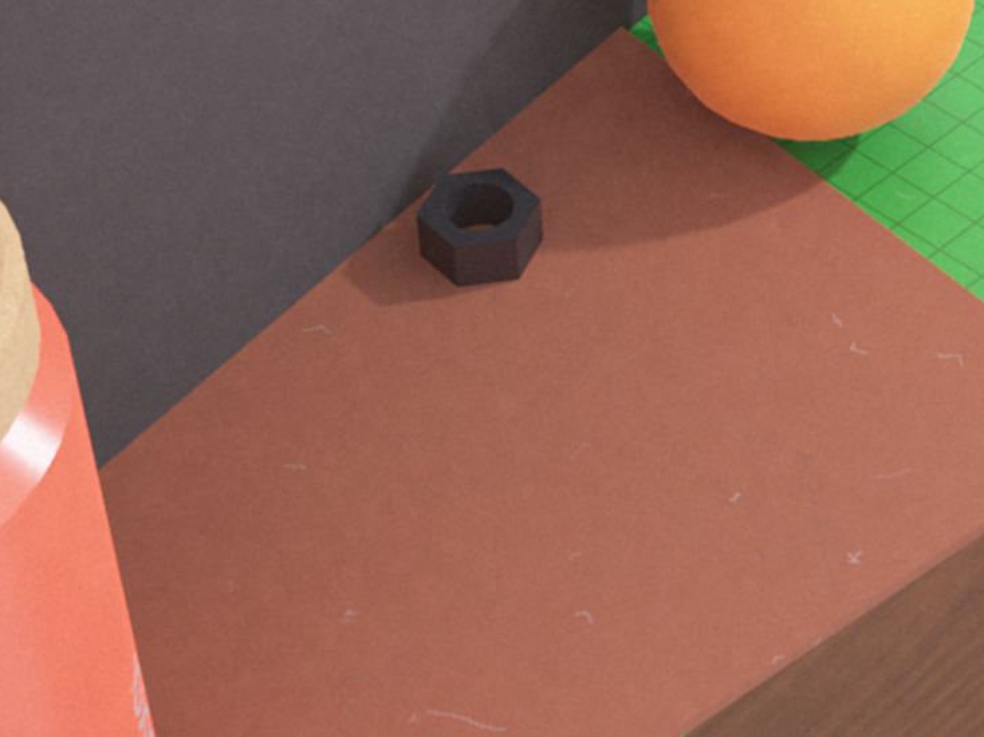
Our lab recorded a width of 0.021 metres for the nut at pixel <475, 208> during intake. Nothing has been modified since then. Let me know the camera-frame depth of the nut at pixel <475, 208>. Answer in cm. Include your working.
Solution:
Actual span: about 2.1 cm (given)
Edges: (419, 235), (541, 220)
Apparent span = sqrt((541 - 419)^2 + (235 - 220)^2) = 123 px
Focal length: about 2850 px
Distance from the camera = focal length * actual span / apparent span = 2850 * 2.1 / 123 = 48.7 cm
